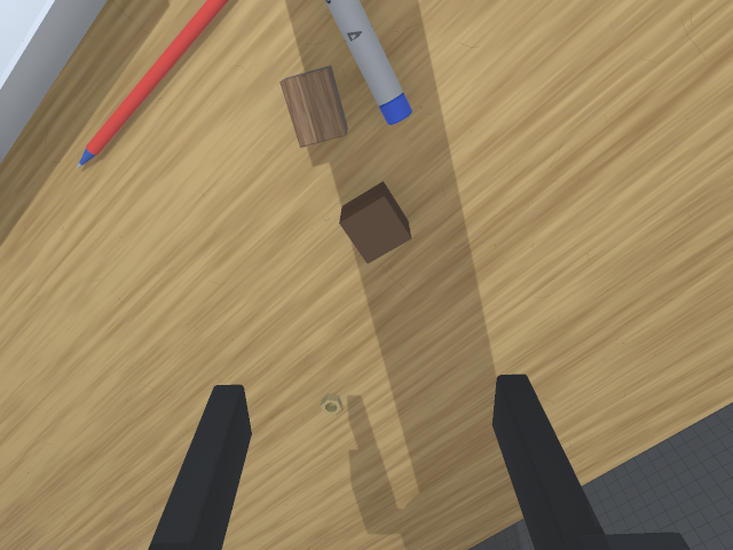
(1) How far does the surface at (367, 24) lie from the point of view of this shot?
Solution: 24.5 cm
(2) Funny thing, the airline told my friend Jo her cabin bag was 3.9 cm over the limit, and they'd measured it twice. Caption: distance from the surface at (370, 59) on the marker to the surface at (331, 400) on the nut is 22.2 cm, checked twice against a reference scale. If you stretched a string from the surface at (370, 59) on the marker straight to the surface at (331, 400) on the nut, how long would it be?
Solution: 22.2 cm
